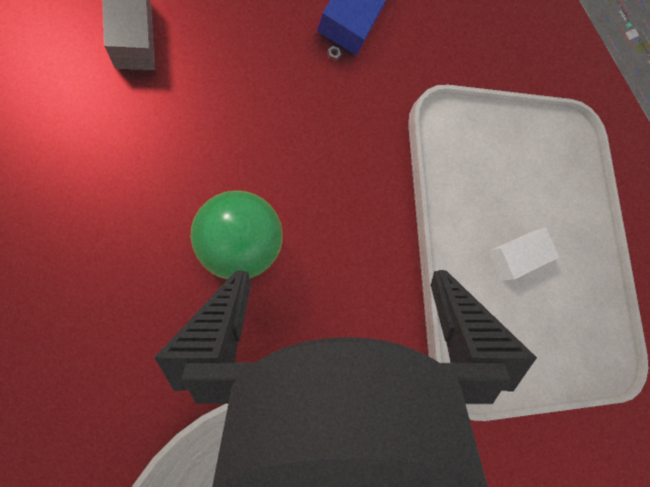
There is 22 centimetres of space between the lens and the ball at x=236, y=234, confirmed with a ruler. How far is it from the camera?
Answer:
22 centimetres
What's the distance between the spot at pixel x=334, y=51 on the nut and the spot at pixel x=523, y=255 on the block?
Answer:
23.2 centimetres
